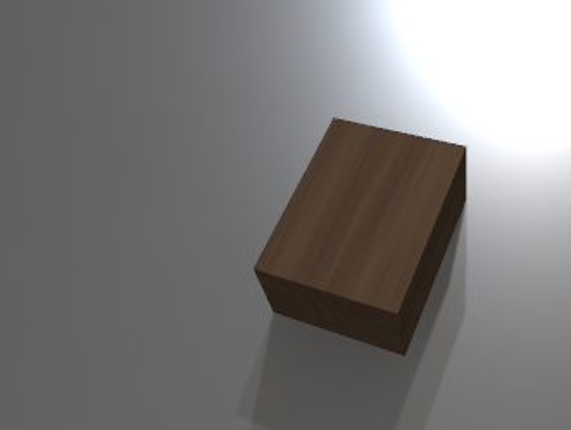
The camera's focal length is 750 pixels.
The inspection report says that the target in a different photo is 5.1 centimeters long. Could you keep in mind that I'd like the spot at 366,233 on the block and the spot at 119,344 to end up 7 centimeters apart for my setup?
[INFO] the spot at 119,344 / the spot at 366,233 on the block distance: 6.3 centimeters
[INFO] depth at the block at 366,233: 15.2 centimeters
